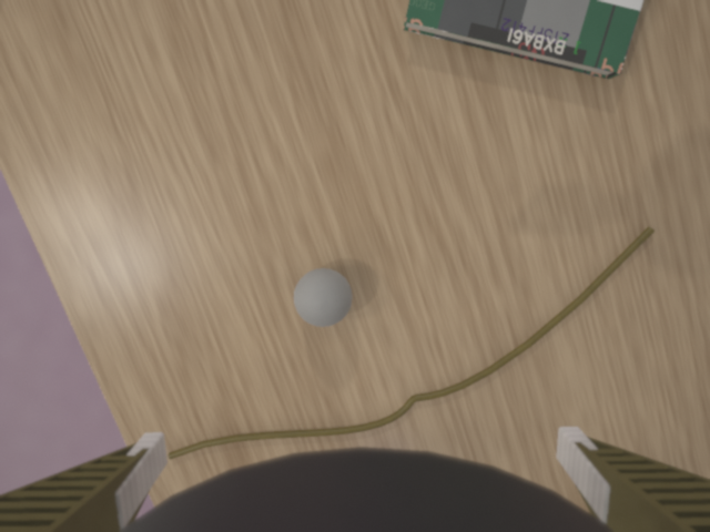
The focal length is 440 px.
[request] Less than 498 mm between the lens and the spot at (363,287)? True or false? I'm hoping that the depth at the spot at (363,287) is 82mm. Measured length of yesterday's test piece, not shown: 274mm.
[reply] true
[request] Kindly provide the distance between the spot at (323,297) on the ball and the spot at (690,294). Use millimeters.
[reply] around 264 mm
